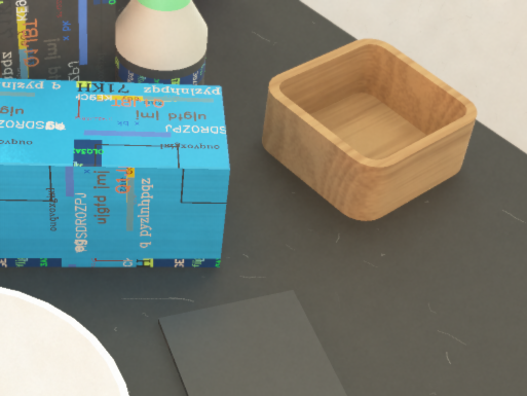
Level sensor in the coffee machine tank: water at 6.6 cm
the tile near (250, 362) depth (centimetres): 53.4
